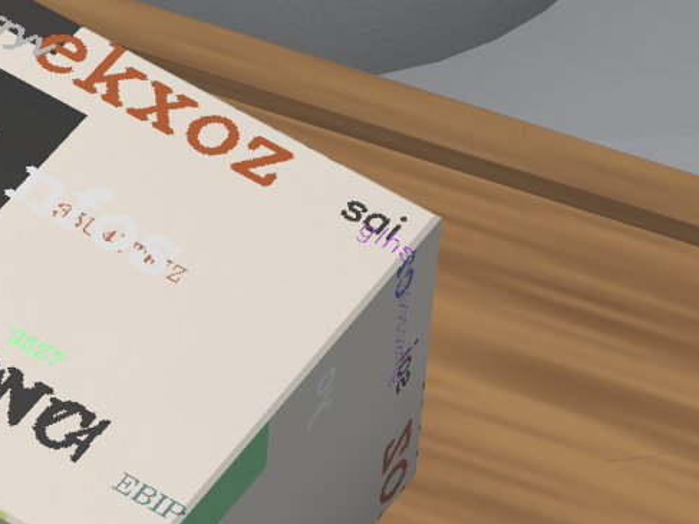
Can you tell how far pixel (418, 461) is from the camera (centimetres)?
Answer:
about 78.4 cm
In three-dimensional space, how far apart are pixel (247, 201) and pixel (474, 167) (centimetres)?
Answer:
about 26.5 cm
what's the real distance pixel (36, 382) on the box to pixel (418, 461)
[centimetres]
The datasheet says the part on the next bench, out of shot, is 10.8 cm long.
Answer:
about 9.2 cm
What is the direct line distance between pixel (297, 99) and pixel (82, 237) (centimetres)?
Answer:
about 27.4 cm
